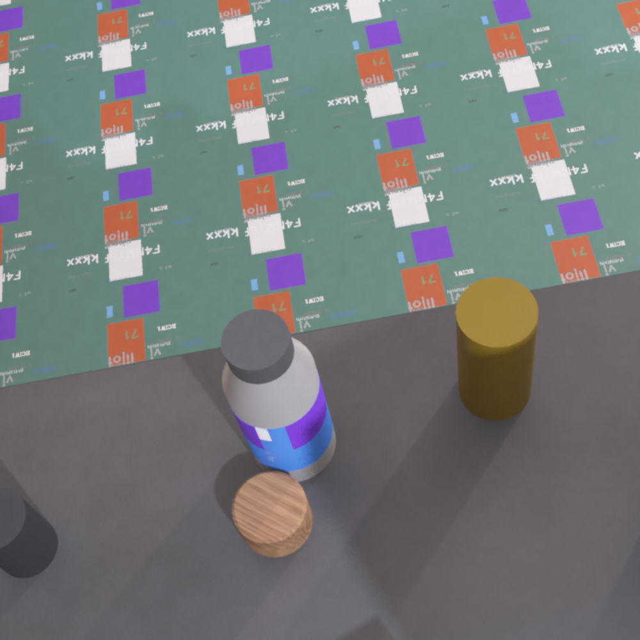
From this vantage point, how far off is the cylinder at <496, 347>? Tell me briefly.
It's roughly 46.4 cm from the lens.
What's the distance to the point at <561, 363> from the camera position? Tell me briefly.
About 54.2 cm from the camera.
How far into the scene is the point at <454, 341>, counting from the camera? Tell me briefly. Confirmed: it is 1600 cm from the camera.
1600 cm can't be right. It looks like about 55.7 cm.
